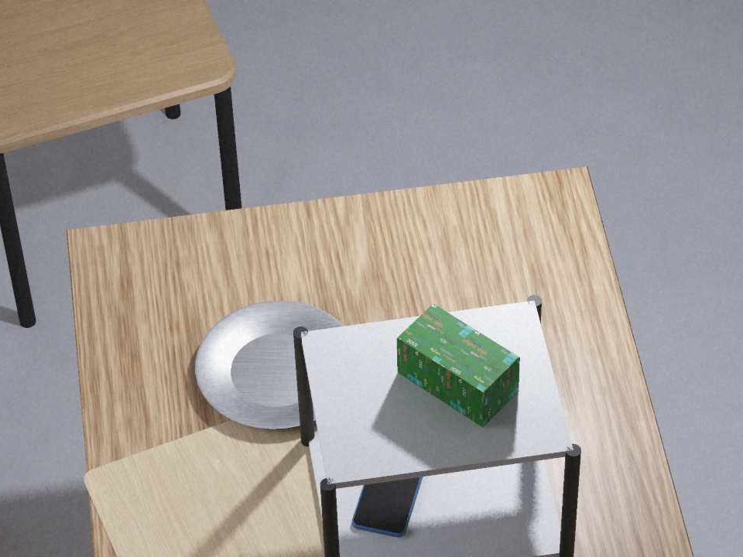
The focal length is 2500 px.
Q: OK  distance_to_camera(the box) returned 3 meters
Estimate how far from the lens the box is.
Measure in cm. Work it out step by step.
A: Depth ≈ 300.0 cm, as given
Answer: 300.0 cm
